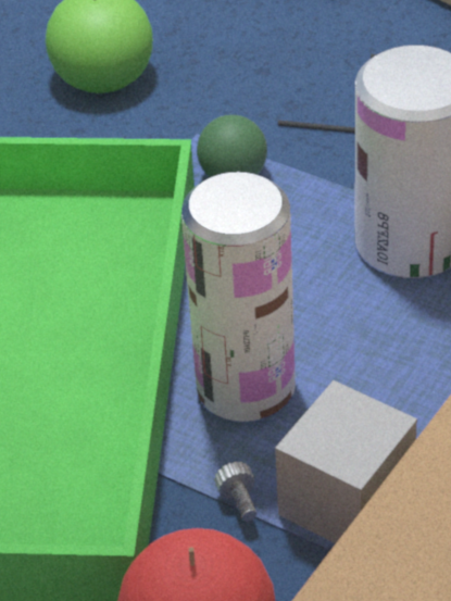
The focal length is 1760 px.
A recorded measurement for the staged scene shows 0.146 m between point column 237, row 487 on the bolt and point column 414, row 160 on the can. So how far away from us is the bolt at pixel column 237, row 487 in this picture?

It's 0.642 m away.

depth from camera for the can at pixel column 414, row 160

It's 0.681 m away.

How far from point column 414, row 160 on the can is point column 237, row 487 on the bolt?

I'll go with the given 0.146 m.

